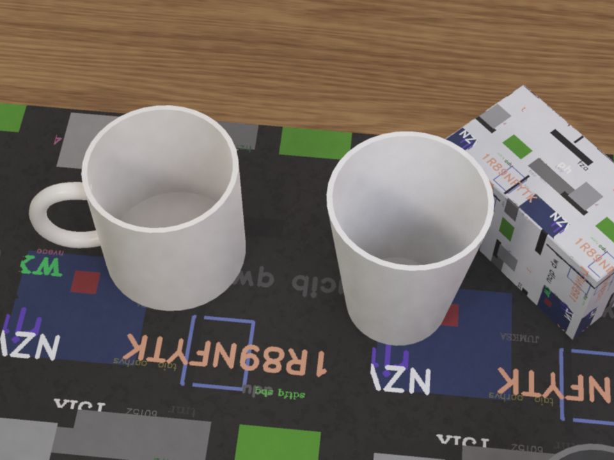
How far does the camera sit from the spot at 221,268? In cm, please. 68.7 cm
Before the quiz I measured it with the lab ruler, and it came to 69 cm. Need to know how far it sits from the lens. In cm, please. 69 cm
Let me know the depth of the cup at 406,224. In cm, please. 69.6 cm
